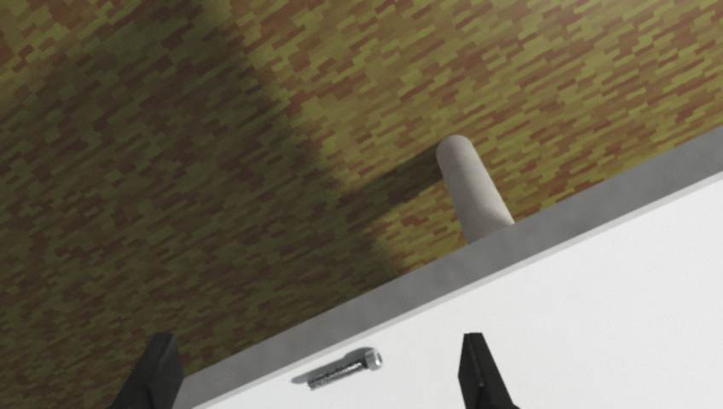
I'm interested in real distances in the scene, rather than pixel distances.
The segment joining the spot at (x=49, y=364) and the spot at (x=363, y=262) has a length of 42.1 inches.
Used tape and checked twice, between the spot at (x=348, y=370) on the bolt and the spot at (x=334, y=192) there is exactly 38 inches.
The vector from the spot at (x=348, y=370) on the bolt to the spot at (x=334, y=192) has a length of 38 inches.
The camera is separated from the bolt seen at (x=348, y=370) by 8.5 inches.
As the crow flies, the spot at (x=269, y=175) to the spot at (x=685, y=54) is 37.7 inches.
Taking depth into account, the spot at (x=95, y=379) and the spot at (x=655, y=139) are 68.3 inches apart.
